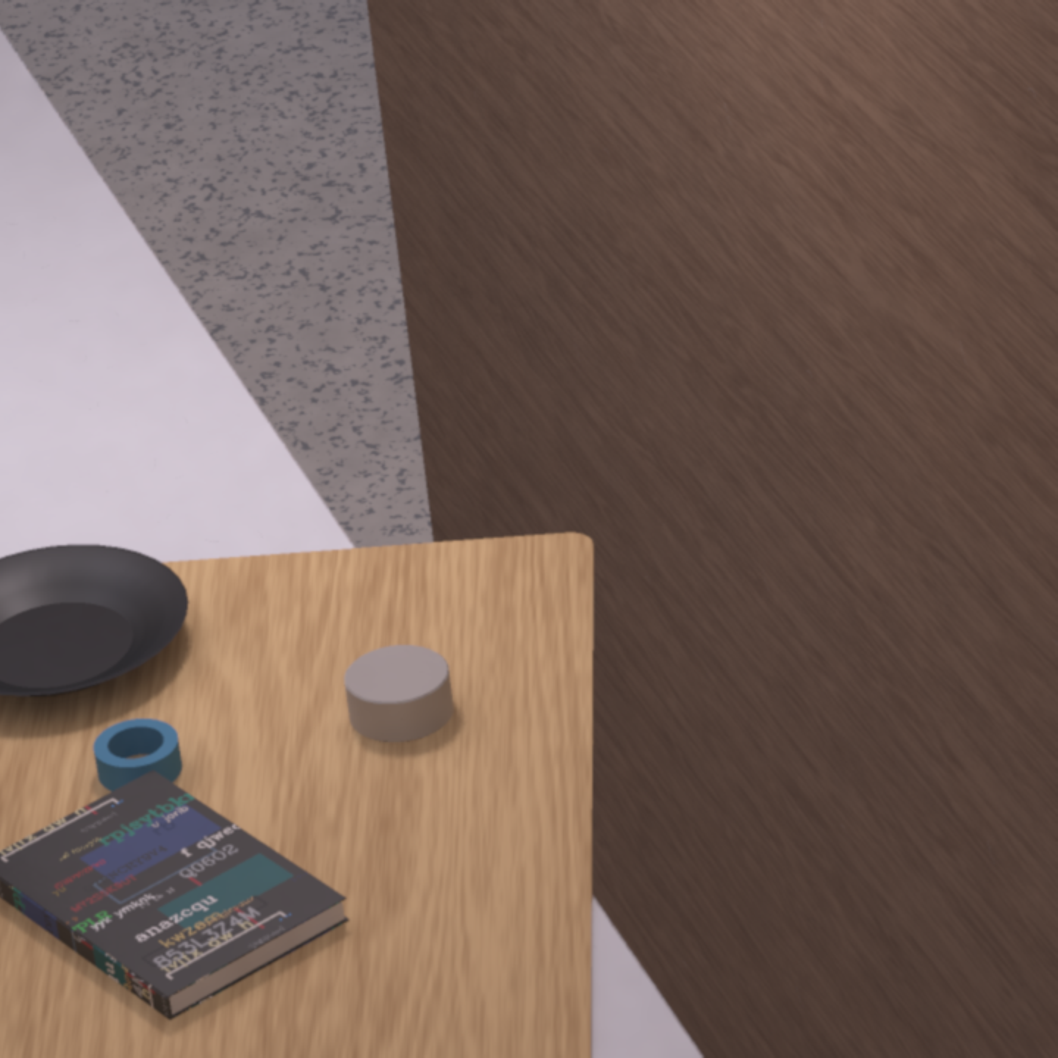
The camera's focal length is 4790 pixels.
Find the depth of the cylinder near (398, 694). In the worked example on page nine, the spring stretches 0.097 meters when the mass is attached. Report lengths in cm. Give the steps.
Actual size ≈ 5.8 cm
Endpoints: (346, 700), (450, 686)
Apparent size = √((450 - 346)² + (700 - 686)²) = 105 px
Depth = focal length × actual size / apparent size = 4790 × 5.8 / 105 = 264.6 cm
